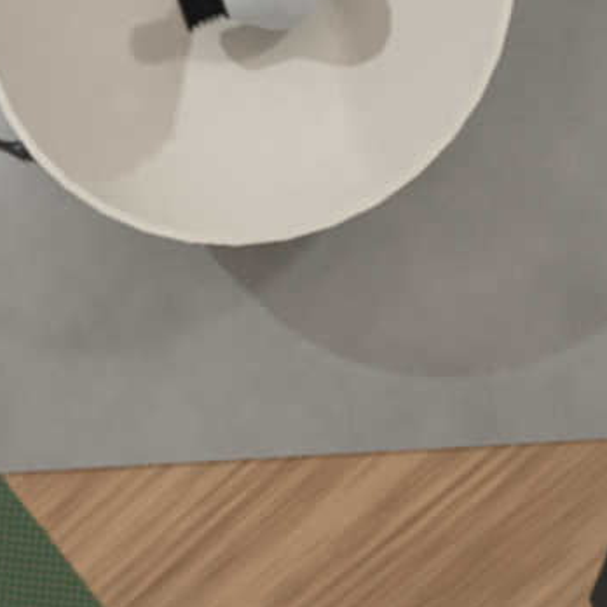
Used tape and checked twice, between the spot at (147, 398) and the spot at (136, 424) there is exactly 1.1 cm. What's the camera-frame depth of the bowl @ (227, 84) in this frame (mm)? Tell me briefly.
299 millimeters.

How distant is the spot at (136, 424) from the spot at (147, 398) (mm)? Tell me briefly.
It comes to 11 millimeters.

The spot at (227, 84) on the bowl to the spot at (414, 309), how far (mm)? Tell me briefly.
115 millimeters

